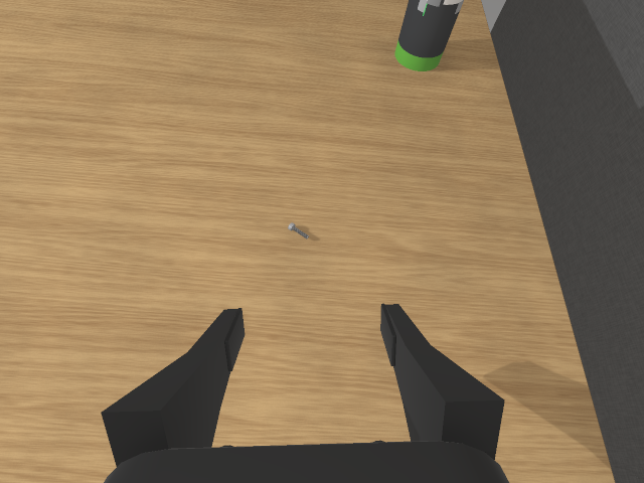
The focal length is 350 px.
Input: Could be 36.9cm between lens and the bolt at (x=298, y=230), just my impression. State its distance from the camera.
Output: 26.1cm
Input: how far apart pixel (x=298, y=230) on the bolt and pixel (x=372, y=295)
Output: 7.1cm
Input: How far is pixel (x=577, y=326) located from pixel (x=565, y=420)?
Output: 54cm
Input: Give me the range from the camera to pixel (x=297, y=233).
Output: 26.4cm
